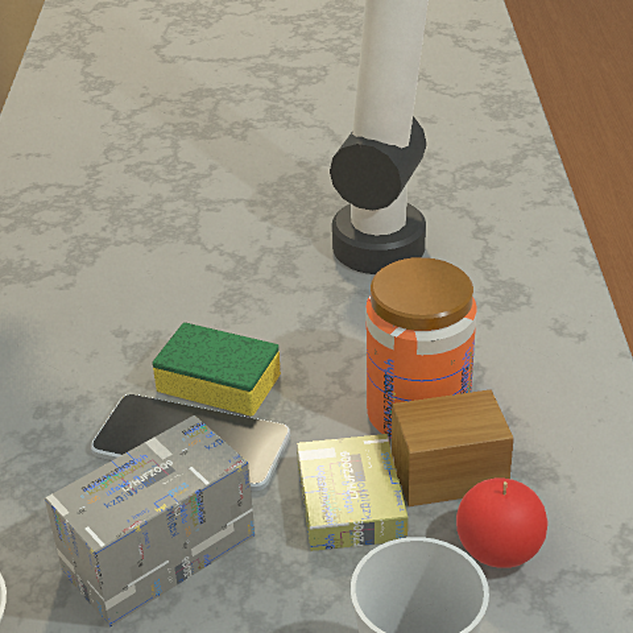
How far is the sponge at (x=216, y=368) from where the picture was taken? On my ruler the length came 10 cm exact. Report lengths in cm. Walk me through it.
Real size ~ 10.0 cm (as stated)
Endpoints: (158, 353), (273, 382)
Apparent size = sqrt((273 - 158)**2 + (382 - 353)**2) = 119 px
Focal length ~ 1200 px
Depth = focal length * real size / apparent size = 1200 * 10.0 / 119 = 100.8 cm
